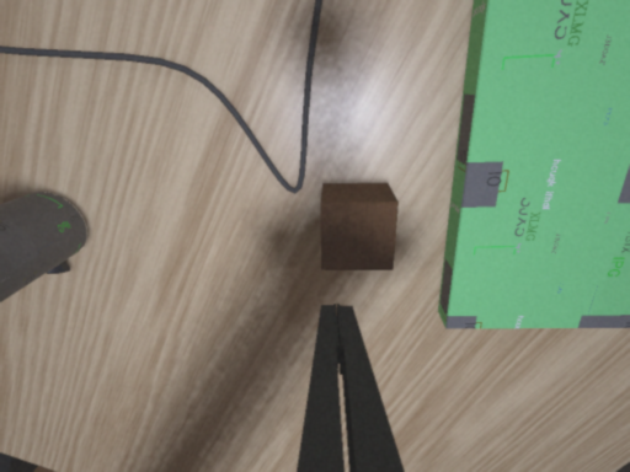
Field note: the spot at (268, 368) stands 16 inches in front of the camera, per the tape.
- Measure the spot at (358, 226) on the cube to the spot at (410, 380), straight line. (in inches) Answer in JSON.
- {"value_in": 9.3}
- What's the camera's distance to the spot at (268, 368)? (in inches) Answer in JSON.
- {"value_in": 16}
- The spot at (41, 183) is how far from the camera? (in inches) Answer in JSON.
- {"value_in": 12.9}
